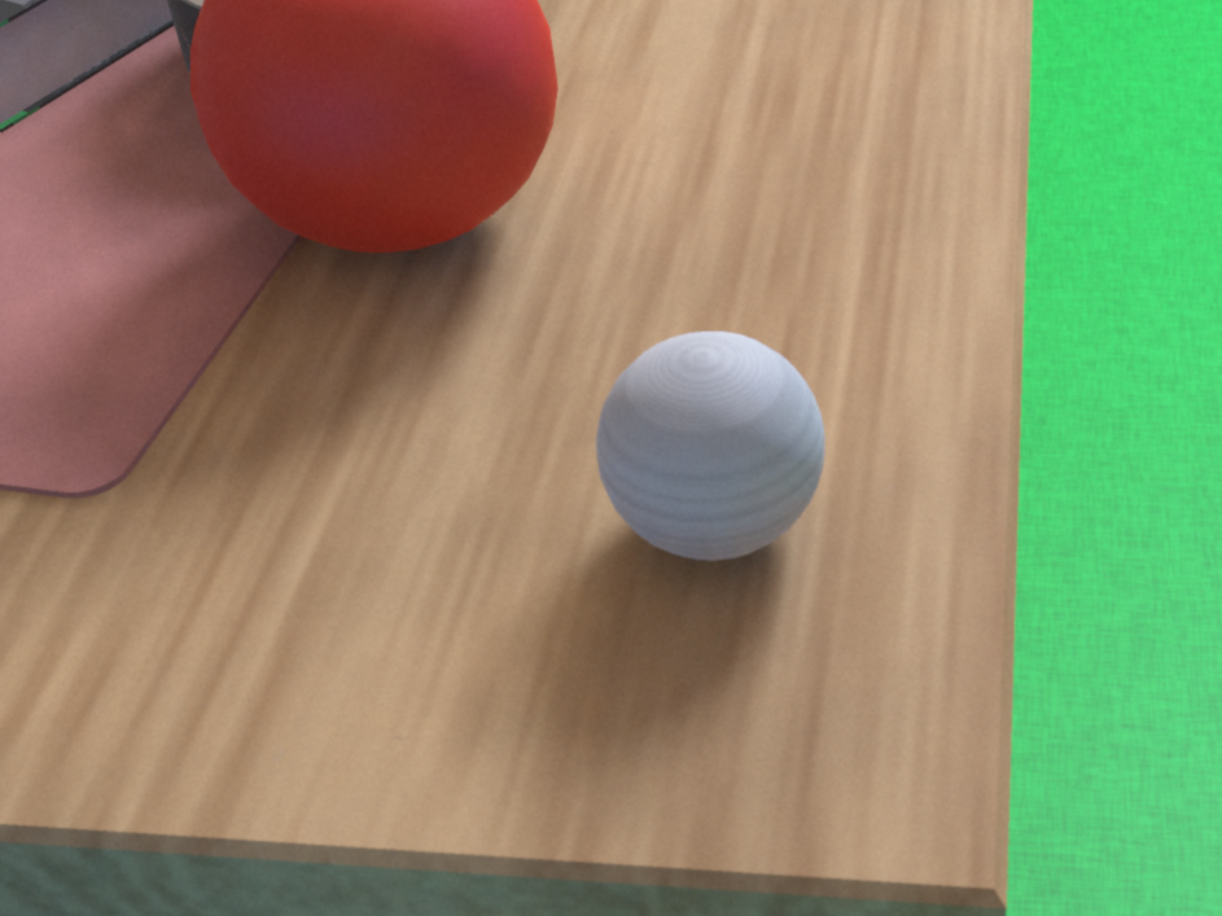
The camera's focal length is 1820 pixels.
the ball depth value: 29.8 cm.
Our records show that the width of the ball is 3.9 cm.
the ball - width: 3.9 cm.
